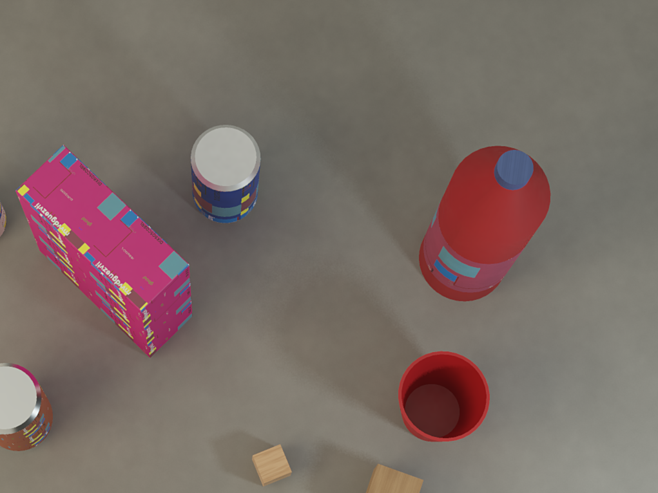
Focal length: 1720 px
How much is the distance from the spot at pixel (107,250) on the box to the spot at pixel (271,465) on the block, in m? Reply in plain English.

I'd say 0.29 m.

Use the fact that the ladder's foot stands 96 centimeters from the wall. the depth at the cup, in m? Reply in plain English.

It's roughly 1.68 m from the lens.

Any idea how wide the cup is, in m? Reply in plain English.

Maybe 0.09 m.

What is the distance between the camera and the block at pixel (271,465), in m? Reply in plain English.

Close to 1.64 m.

